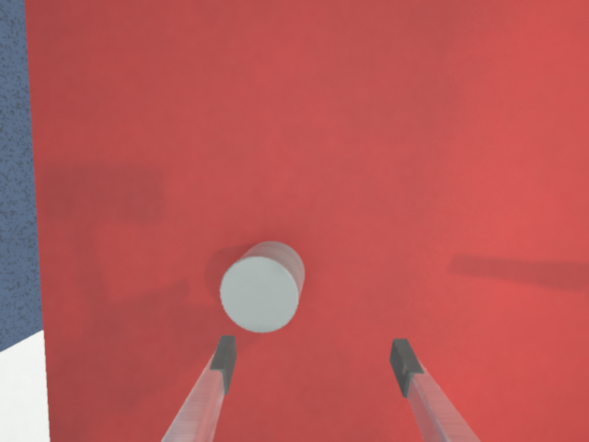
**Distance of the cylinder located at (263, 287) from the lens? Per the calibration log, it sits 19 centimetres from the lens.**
19 centimetres.

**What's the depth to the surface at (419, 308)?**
Roughly 22.8 centimetres.

